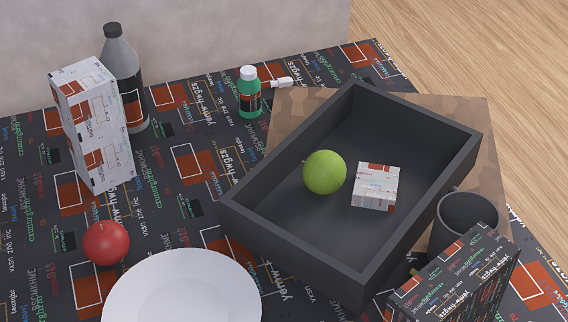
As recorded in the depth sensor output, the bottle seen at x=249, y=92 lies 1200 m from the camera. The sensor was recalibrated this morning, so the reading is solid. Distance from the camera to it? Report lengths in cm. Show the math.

1200 m can't be right, so I'll go by the picture.
True size: about 4.3 cm
Endpoints: (237, 91), (260, 91)
Size in the image = 260 - 237 = 23 px
Focal length: about 680 px
Distance from the camera = focal length * true size / size in the image = 680 * 4.3 / 23 = 127.1 cm
